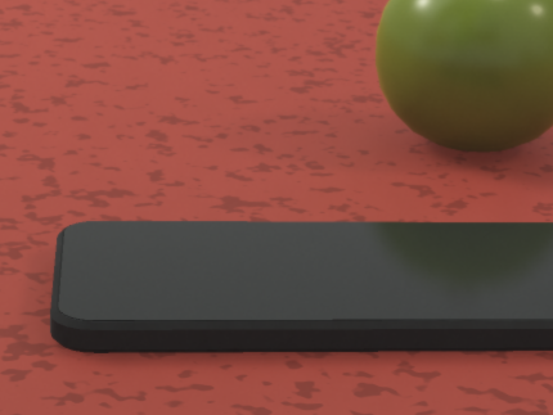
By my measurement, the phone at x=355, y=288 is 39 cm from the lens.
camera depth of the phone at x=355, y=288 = 39 cm
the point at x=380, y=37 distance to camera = 51 cm
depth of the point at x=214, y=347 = 37 cm
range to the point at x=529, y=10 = 49 cm
